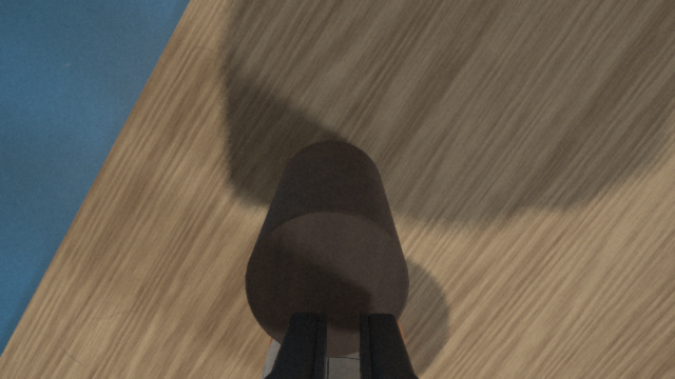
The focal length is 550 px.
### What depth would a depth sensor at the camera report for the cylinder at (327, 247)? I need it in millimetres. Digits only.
116

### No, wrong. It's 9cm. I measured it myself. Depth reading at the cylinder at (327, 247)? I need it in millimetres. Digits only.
90

